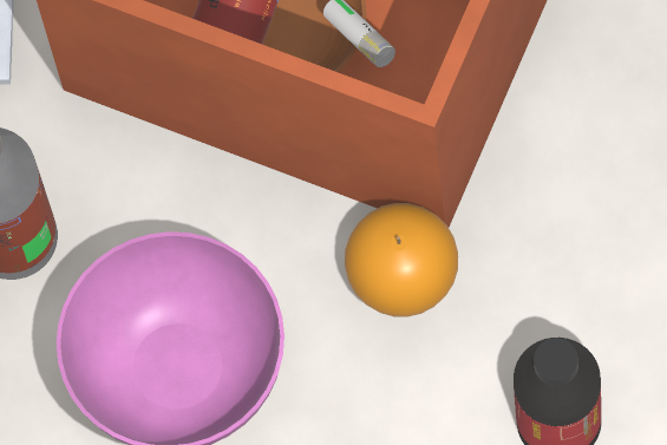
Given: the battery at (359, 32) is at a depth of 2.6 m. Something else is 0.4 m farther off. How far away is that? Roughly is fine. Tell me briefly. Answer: That comes to 3 m.
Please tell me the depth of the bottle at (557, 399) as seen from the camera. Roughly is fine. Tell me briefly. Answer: The camera is 2.5 m from the bottle at (557, 399).
